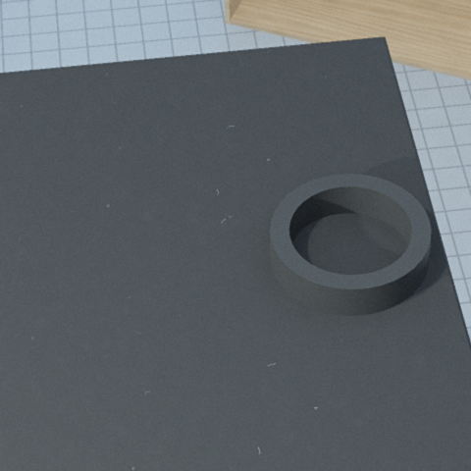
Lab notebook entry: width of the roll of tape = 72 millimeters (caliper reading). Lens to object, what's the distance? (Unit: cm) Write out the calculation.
Actual span: about 7.2 cm (given)
Endpoints: (270, 244), (430, 244)
Span in pixels = 430 - 270 = 160 px
Focal length: about 1730 px
Depth = focal length * actual span / span in pixels = 1730 * 7.2 / 160 = 77.8 cm
